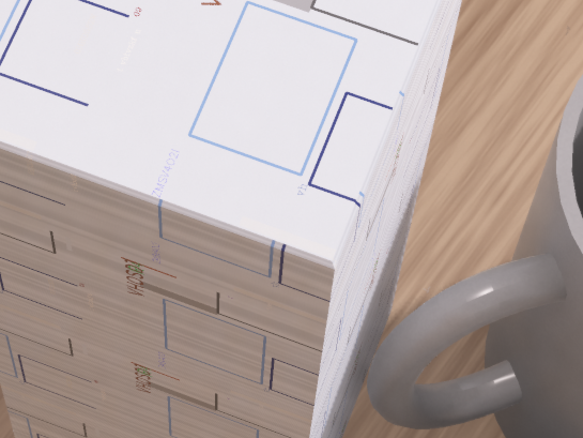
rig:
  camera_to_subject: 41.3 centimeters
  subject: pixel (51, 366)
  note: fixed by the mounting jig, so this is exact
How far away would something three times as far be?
123.9 centimeters
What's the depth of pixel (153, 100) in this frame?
32.6 centimeters
